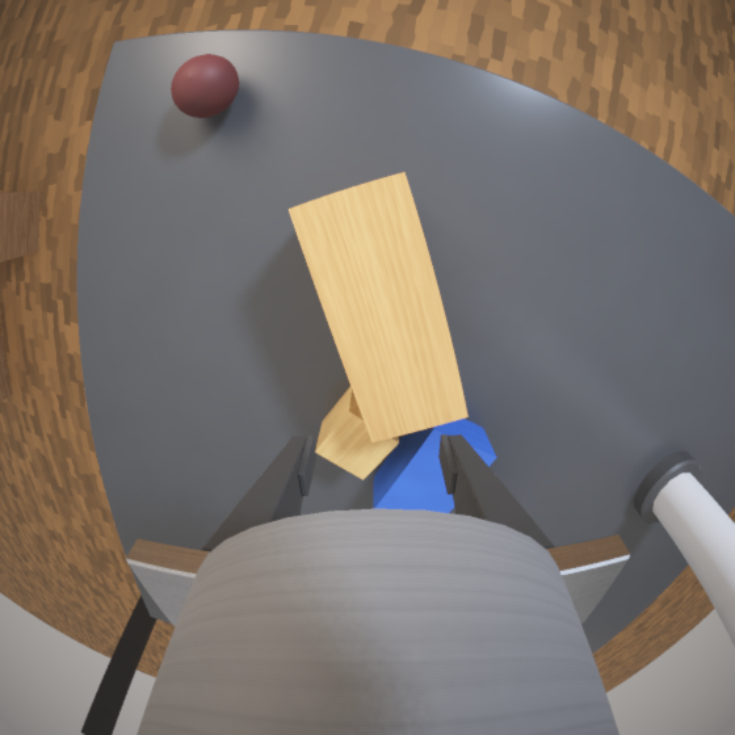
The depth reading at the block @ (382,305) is 17.2 cm.
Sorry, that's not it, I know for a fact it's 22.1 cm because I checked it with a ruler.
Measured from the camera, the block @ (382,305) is 22.1 cm away.
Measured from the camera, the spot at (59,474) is 172.6 cm away.
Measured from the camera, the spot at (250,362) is 33.3 cm away.
